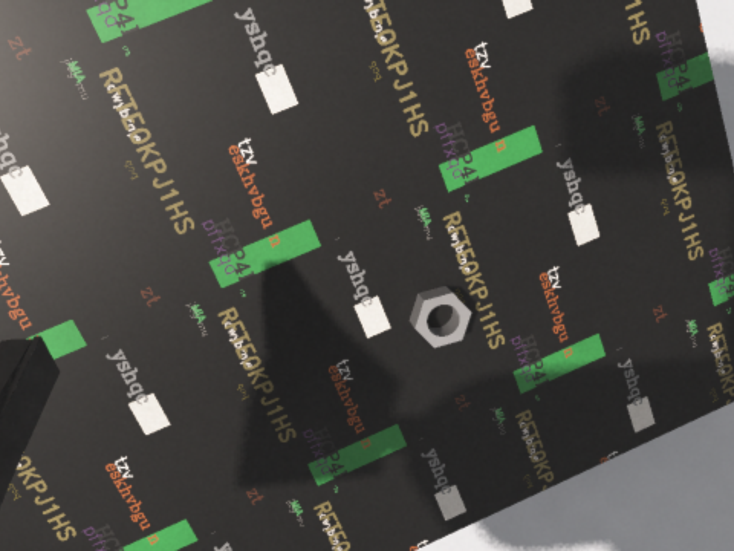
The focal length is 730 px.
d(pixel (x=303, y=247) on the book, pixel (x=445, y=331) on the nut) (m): 0.042
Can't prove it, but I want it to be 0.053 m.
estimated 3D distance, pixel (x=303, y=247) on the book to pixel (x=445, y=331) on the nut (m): 0.042
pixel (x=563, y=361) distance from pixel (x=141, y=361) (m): 0.109
